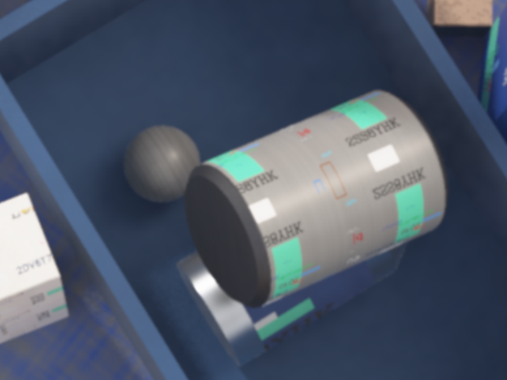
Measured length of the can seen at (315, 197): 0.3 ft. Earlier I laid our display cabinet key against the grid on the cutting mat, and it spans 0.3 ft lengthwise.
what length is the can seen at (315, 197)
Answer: 0.3 ft.
